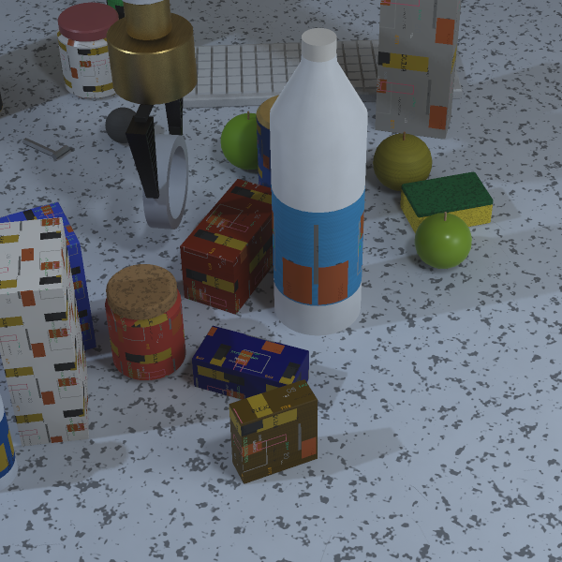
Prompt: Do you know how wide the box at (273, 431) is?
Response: Roughly 7.8 centimetres

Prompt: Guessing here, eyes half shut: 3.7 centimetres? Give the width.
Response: Roughly 7.8 centimetres

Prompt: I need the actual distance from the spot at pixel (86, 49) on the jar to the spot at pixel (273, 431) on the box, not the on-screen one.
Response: Roughly 64.8 centimetres

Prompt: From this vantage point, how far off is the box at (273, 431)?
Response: Roughly 105.4 centimetres

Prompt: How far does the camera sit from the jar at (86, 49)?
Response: Roughly 149.8 centimetres

